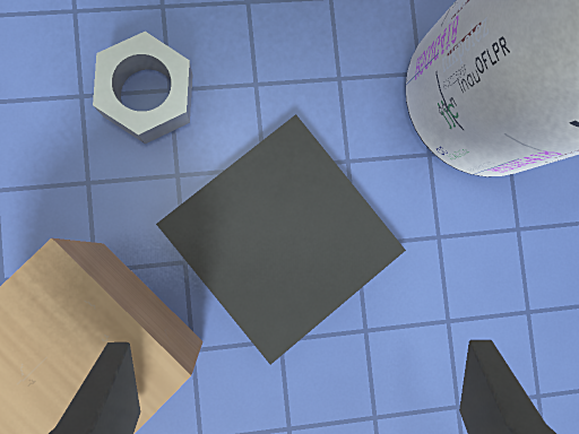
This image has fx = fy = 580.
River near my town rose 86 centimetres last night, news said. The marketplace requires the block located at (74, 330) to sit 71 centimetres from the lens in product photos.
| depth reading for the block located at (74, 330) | 12 centimetres |
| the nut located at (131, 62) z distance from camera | 17 centimetres |
